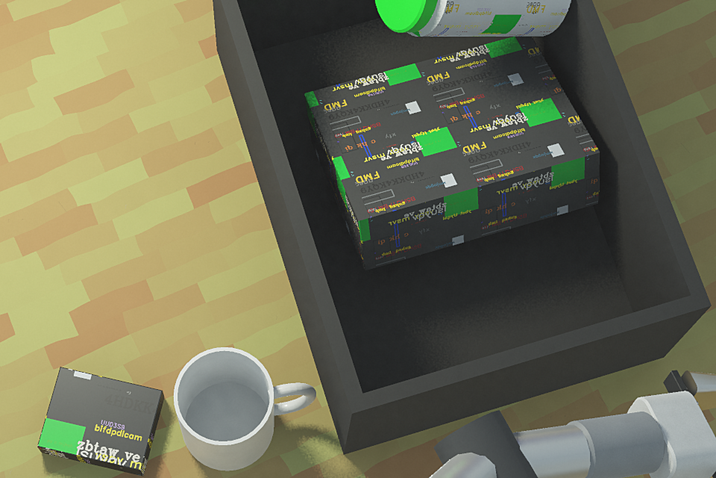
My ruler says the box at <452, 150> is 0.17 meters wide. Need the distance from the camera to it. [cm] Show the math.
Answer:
True size = 17.0 cm (your figure)
Endpoints: (329, 183), (576, 112)
Apparent size = √((576 − 329)² + (183 − 112)²) = 257 px
Focal length ≈ 1640 px
Distance from the camera = focal length × true size ÷ apparent size = 1640 × 17.0 ÷ 257 = 108.5 cm
